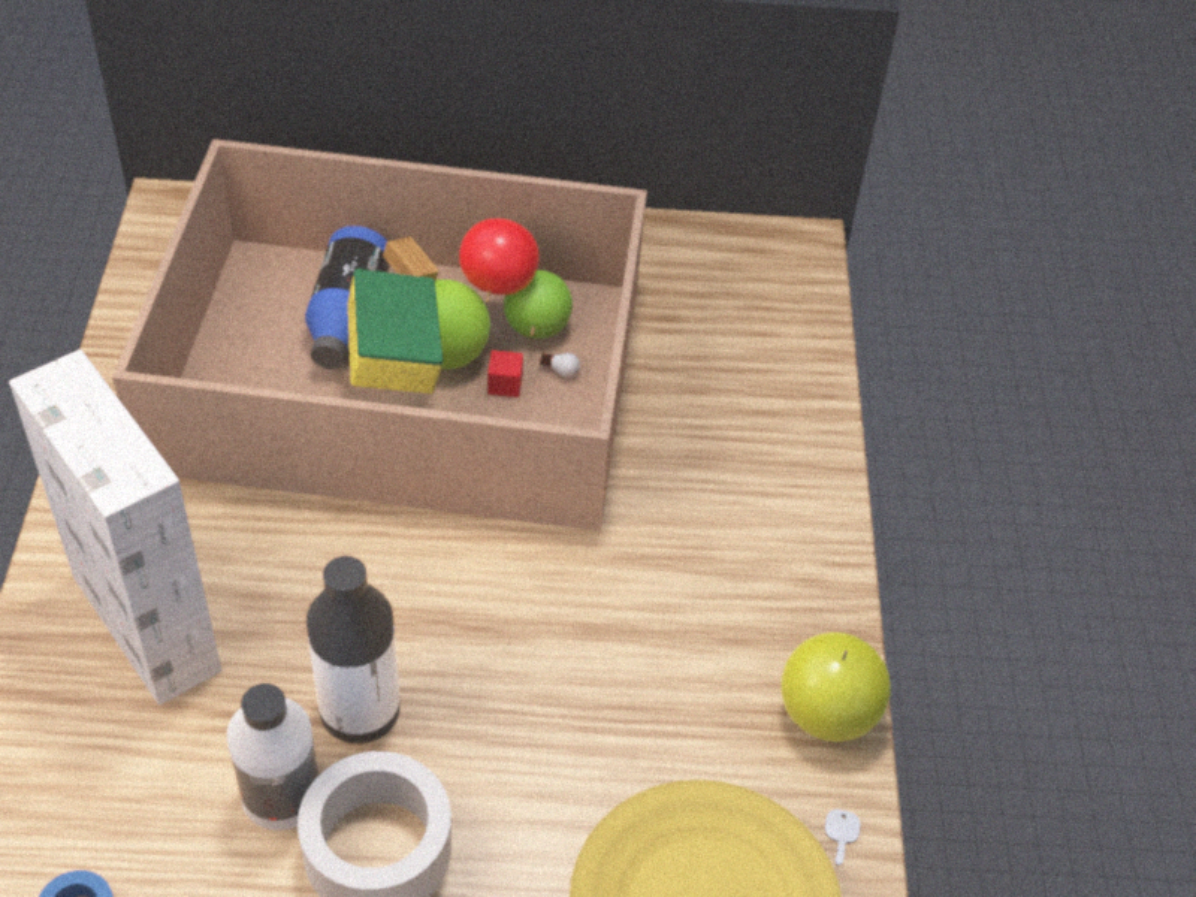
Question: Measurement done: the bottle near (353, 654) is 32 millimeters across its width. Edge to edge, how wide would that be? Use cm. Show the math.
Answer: Actual size = 3.2 cm (from the question)
There's nothing to calculate: the width is 3.2 cm.
